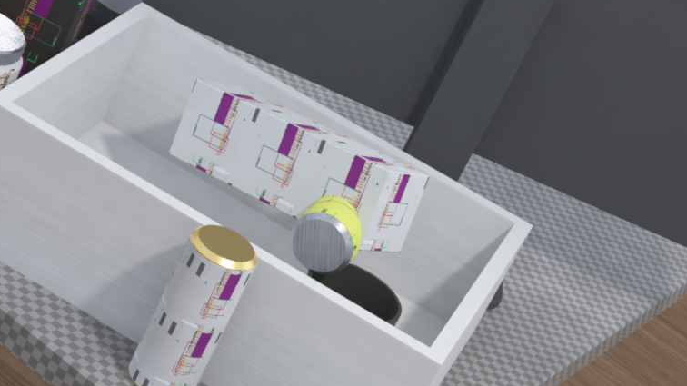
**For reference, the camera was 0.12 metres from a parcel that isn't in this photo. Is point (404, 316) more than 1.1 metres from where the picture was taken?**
Yes

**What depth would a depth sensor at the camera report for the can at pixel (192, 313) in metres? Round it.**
The camera is 1.5 metres from the can at pixel (192, 313).

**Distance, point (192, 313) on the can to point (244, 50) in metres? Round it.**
About 0.4 metres apart.

